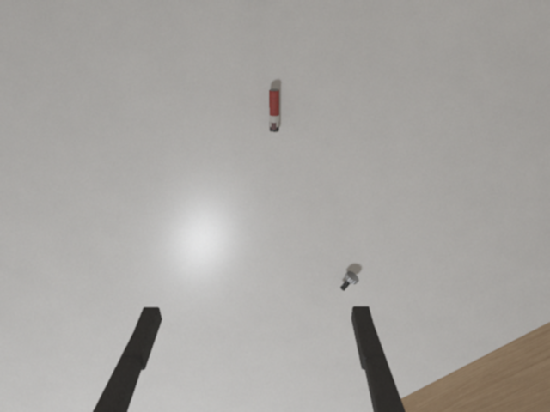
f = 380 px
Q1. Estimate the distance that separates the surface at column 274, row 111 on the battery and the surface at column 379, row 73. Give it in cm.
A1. 11.1 cm

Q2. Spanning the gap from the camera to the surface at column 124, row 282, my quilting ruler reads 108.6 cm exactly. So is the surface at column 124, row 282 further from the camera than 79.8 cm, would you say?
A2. Yes

